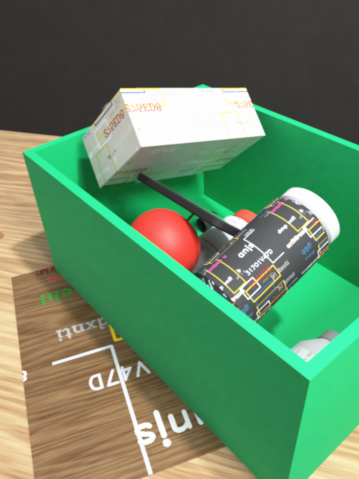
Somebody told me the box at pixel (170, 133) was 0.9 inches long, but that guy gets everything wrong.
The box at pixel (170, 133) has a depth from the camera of 18.3 inches.
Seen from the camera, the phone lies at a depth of 17.1 inches.
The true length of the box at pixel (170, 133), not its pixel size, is 7.8 inches.
